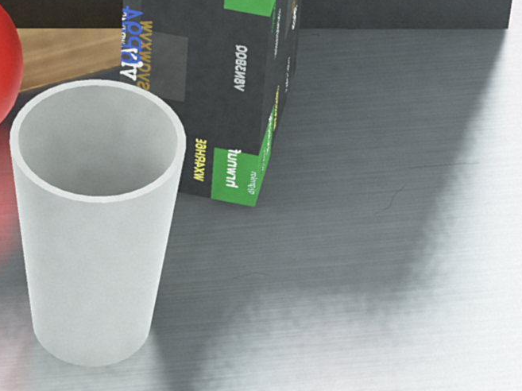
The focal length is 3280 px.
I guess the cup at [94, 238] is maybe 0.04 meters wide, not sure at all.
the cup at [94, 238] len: 0.12 meters
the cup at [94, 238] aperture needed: 0.06 meters
